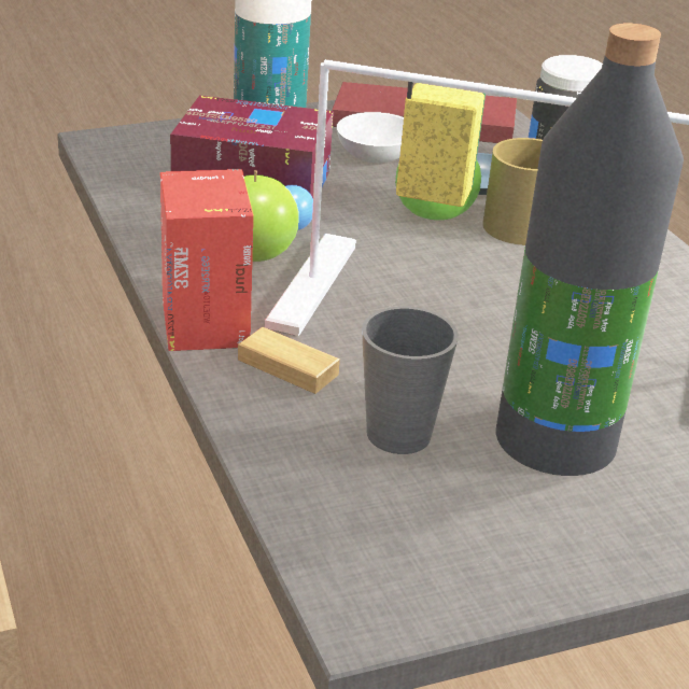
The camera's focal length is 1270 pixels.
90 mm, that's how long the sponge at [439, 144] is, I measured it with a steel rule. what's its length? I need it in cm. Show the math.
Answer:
Physical size ≈ 9.0 cm (given)
There's nothing to calculate: the length is 9.0 cm.
